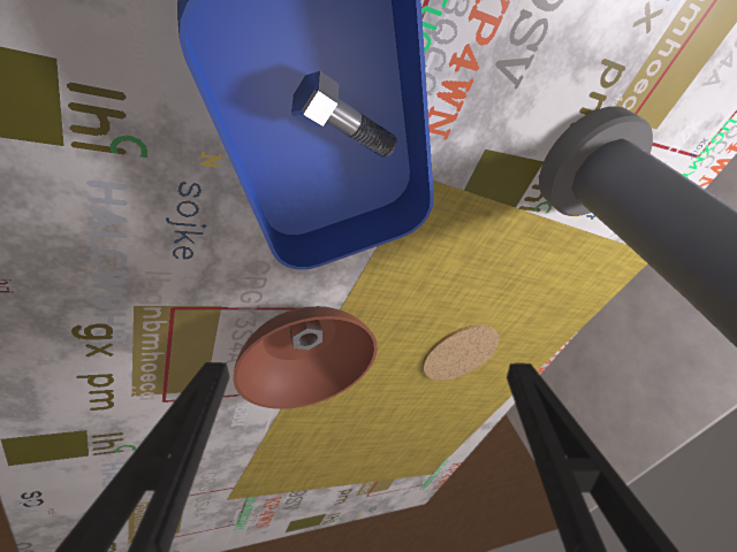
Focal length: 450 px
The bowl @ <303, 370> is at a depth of 42 centimeters.
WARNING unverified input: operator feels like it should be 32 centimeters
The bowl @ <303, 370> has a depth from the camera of 42 centimeters.
